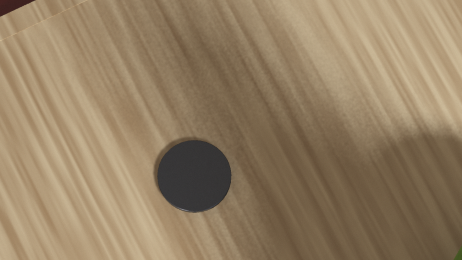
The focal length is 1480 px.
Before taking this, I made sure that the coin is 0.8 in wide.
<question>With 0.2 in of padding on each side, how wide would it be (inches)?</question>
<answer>1.2 in</answer>
